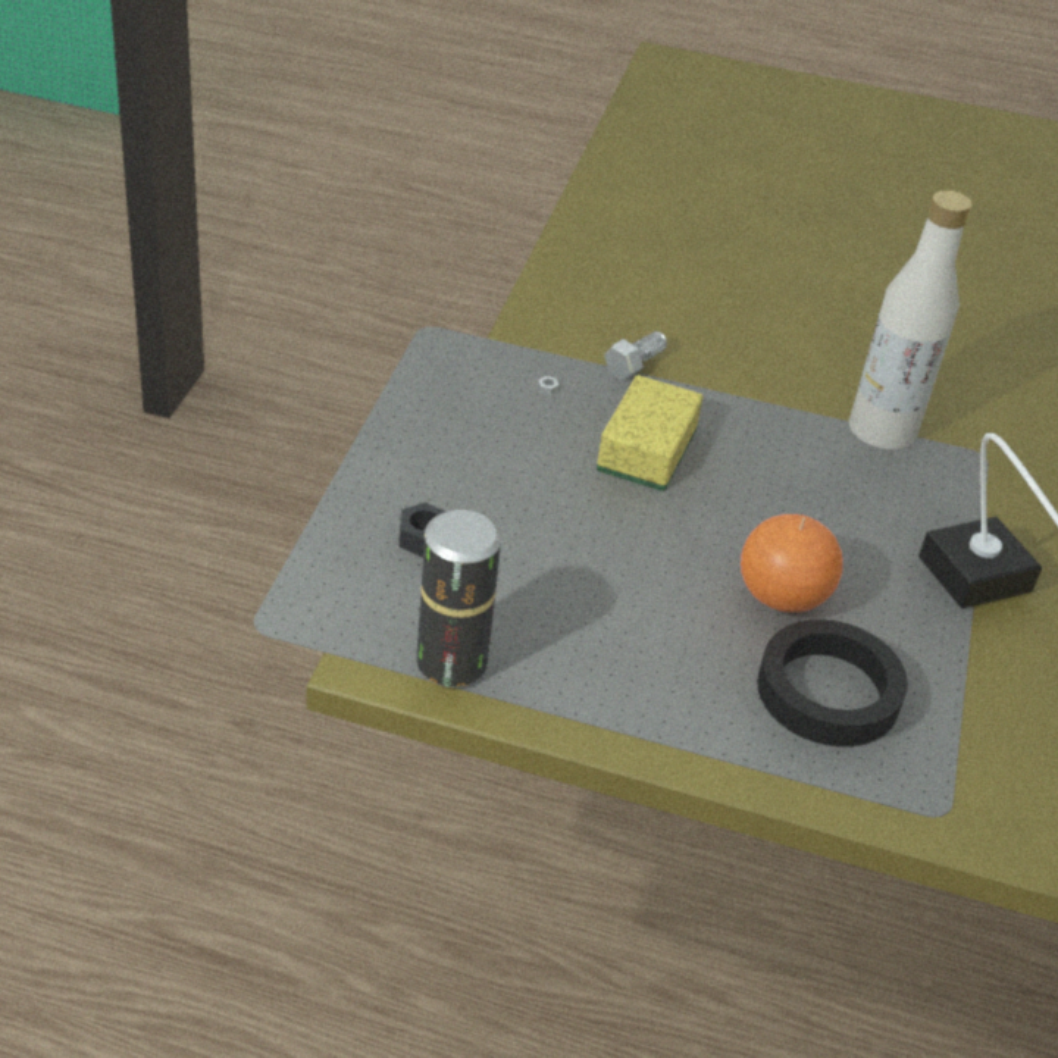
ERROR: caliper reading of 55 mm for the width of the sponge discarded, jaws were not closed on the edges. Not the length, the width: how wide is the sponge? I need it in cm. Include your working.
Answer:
Distance from the camera ≈ 138.6 cm
Edge pixels: (611, 420), (688, 444)
Size in the image = √((688 - 611)² + (444 - 420)²) = 81 px
Focal length ≈ 1660 px
Real size = distance from the camera × size in the image / focal length = 138.6 × 81 / 1660 = 6.8 cm
